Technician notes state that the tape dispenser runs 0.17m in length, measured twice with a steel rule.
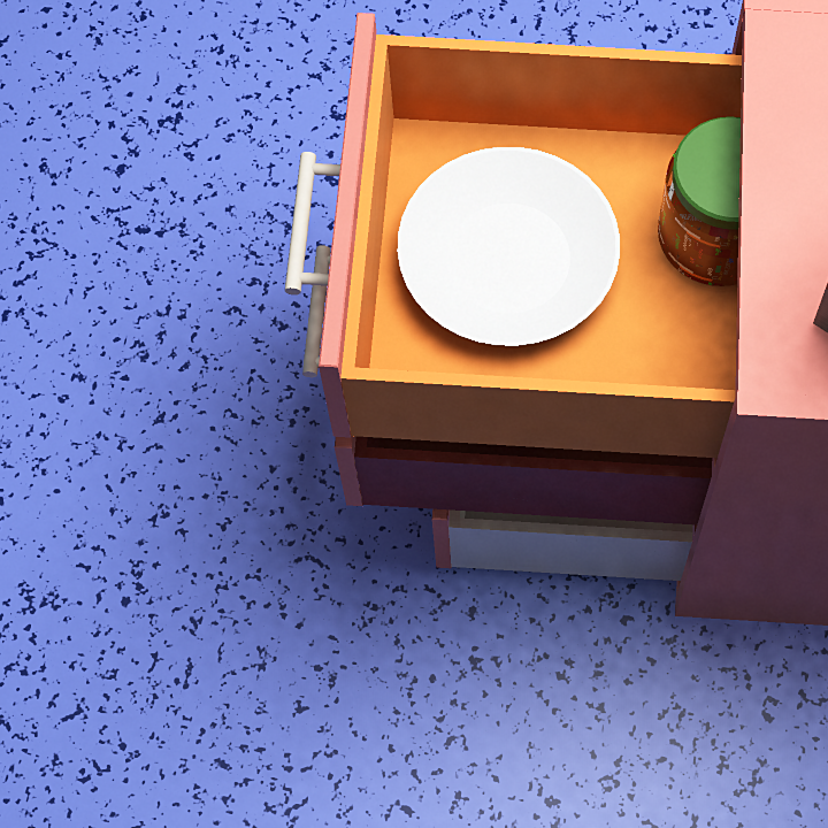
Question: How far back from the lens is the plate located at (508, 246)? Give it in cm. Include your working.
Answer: Physical span ≈ 15.3 cm
Opposite edges: (398, 246), (619, 246)
Apparent span = 619 - 398 = 221 px
Focal length ≈ 1940 px
Depth = focal length × physical span / apparent span = 1940 × 15.3 / 221 = 134.3 cm
